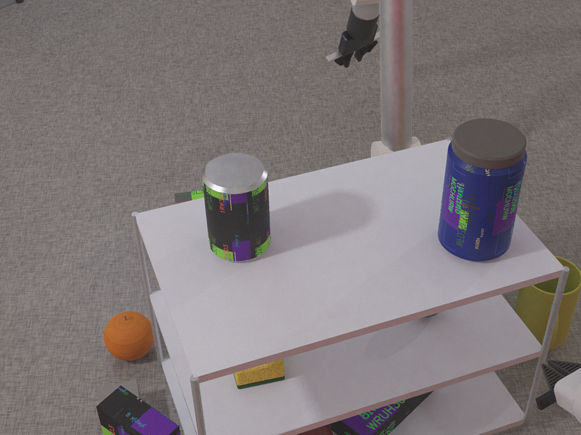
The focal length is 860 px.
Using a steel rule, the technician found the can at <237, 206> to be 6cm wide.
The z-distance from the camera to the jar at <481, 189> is 77cm.
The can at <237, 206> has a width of 6cm.
